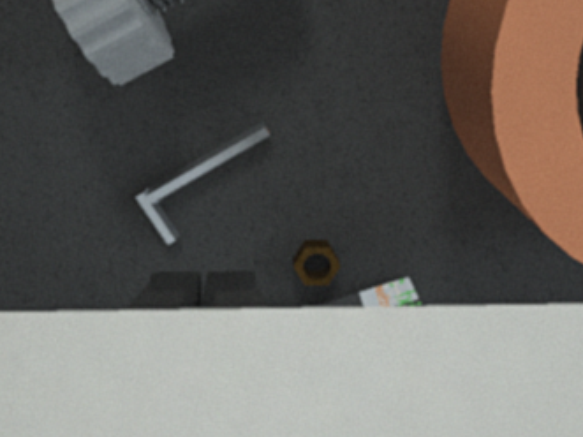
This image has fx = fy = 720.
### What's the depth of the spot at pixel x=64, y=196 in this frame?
22.2cm

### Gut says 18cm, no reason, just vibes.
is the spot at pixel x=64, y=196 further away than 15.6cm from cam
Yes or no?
yes

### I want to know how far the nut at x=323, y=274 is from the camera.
23.1cm

